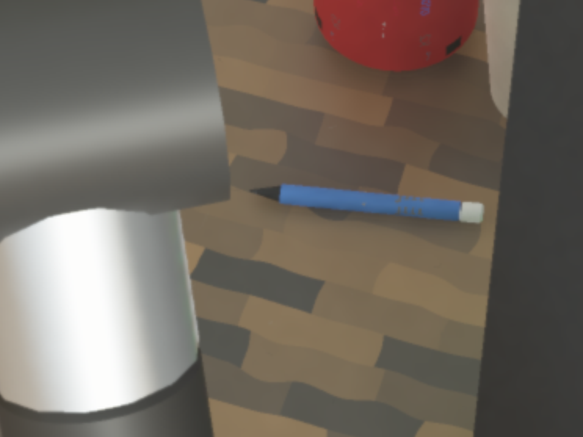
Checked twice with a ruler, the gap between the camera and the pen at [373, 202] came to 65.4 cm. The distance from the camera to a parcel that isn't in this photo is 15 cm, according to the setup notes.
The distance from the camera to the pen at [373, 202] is 65.4 cm.
